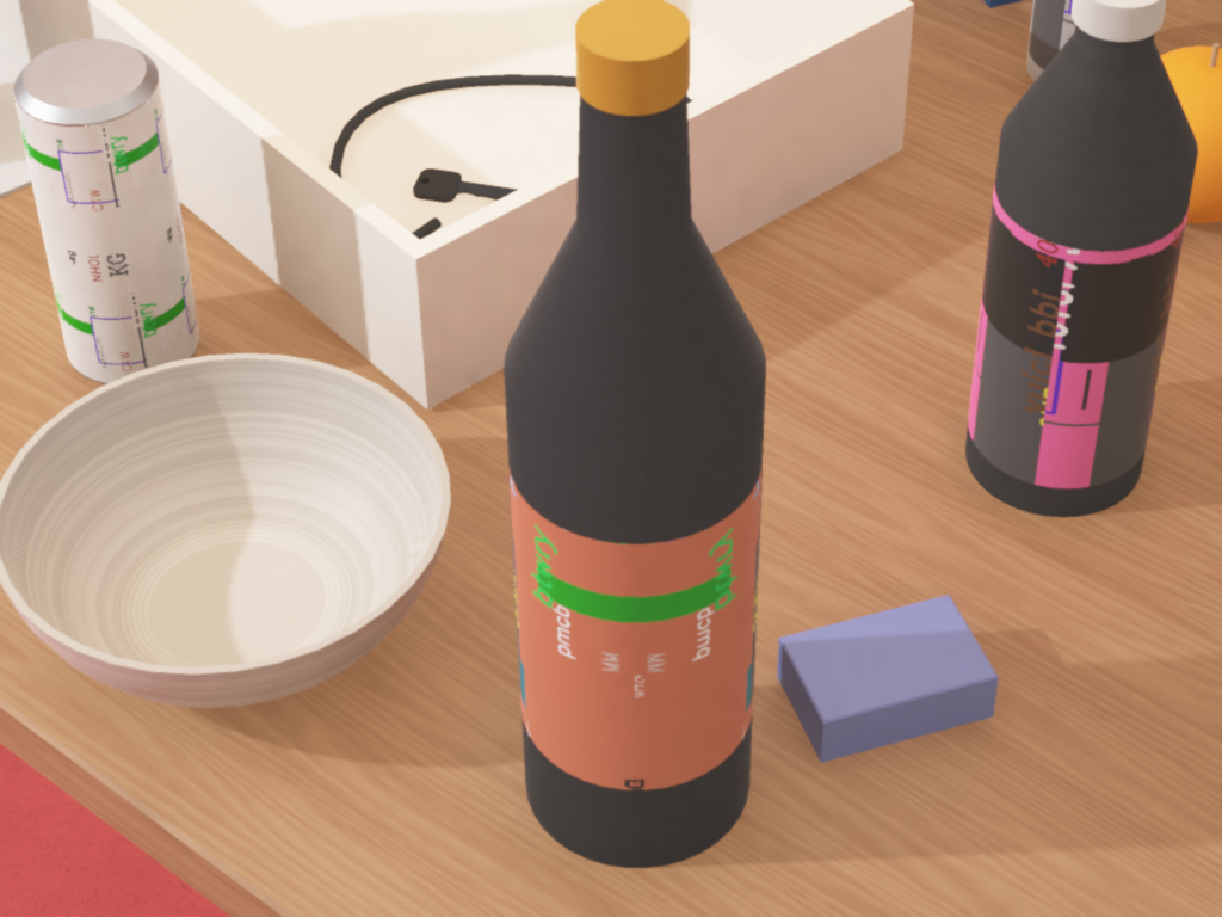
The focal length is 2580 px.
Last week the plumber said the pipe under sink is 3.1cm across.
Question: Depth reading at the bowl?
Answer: approx. 95.8cm

